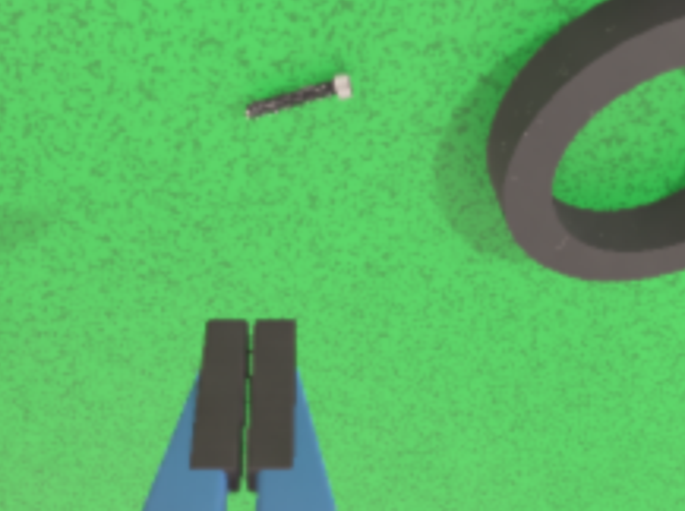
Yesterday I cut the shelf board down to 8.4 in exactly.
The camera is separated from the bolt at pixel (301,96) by 8.1 in.
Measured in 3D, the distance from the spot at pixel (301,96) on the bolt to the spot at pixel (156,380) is 7.2 in.
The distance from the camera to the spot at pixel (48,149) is 8.6 in.
